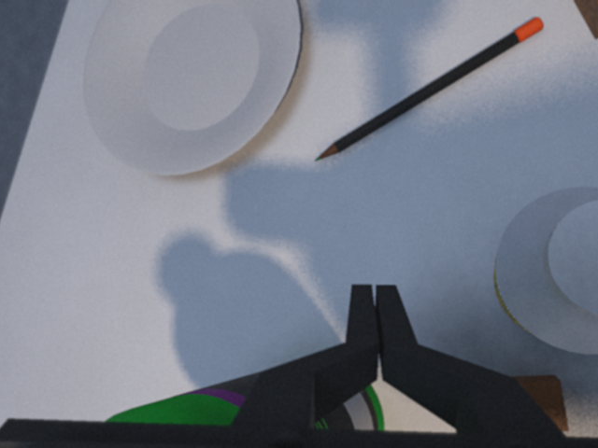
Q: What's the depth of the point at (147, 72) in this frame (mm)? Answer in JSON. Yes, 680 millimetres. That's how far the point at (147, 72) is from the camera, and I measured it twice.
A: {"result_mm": 680}
